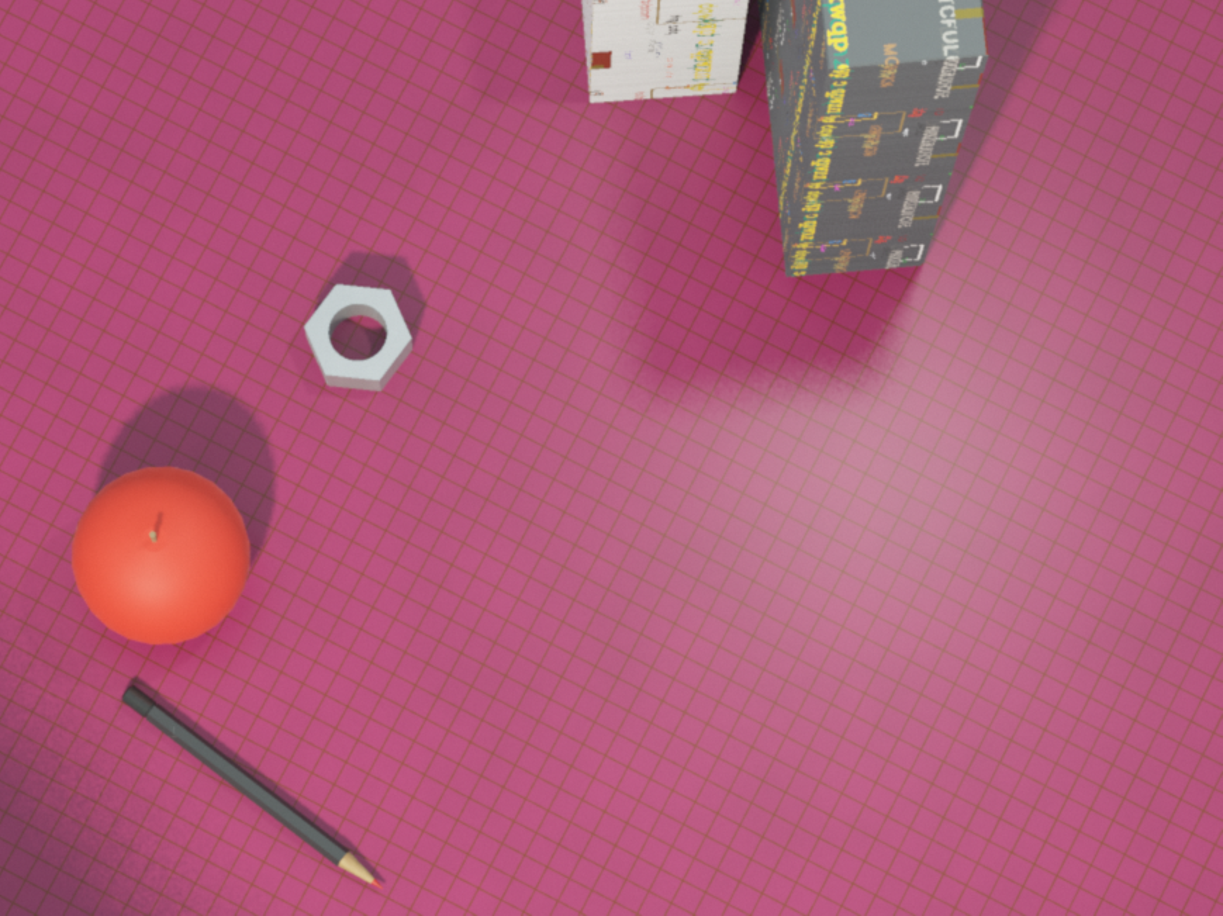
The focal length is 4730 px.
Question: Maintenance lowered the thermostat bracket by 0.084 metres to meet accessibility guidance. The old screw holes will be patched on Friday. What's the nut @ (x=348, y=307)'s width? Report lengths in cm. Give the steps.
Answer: Depth ~ 194.8 cm
Opposite edges: (316, 356), (401, 318)
Size in pixels = sqrt((401 - 316)**2 + (356 - 318)**2) = 93 px
Actual size = depth * size in pixels / focal length = 194.8 * 93 / 4730 = 3.8 cm
